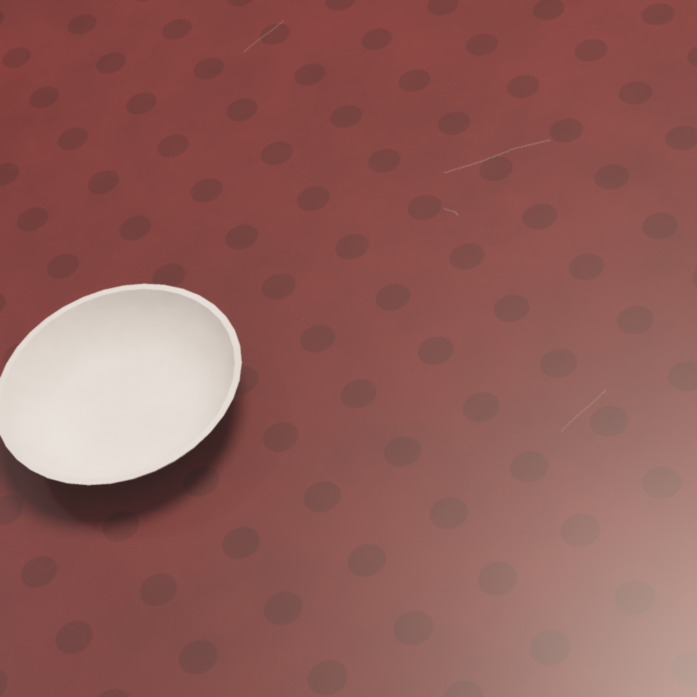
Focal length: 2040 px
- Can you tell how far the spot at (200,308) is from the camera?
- The spot at (200,308) sits about 36.9 inches away.
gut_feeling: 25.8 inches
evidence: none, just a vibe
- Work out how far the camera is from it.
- About 36.9 inches from the camera.
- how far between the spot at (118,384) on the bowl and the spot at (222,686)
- ~6.8 inches
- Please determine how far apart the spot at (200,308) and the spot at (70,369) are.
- Somewhere around 2.7 inches.
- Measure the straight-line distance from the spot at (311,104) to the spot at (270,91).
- Approximately 1 inch.
